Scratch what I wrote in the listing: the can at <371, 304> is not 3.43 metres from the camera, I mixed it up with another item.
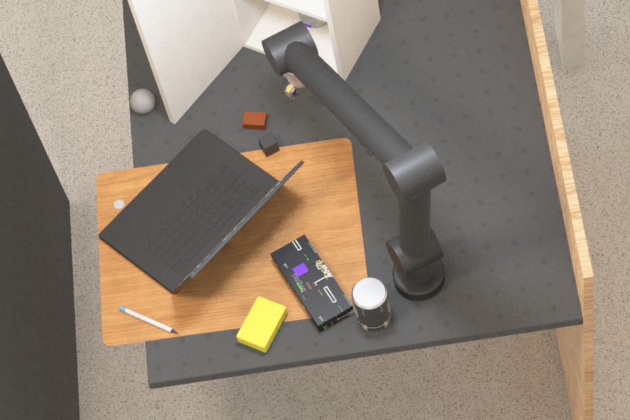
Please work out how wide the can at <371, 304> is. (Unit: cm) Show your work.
Depth ~ 394.7 cm
Opposite edges: (354, 307), (388, 300)
Apparent size = sqrt((388 - 354)**2 + (307 - 300)**2) = 35 px
Focal length ~ 1940 px
Actual size = depth * apparent size / focal length = 394.7 * 35 / 1940 = 7.1 cm
